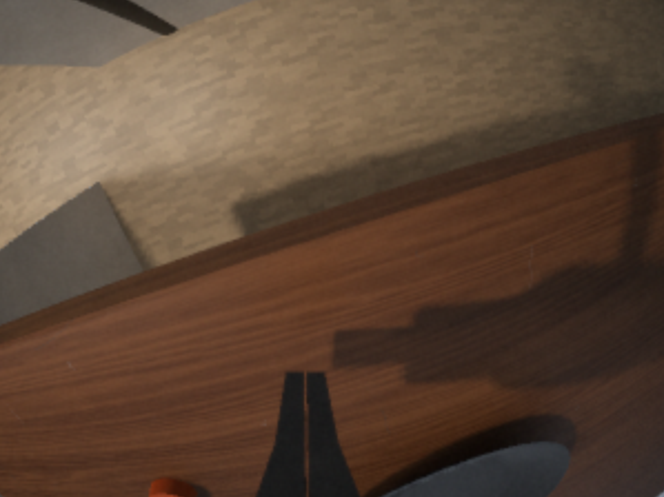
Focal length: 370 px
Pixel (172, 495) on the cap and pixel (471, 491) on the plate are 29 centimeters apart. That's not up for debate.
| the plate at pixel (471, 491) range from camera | 31.3 centimeters. |
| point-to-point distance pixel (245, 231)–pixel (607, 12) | 173.1 centimeters. |
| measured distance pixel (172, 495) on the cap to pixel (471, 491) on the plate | 29 centimeters. |
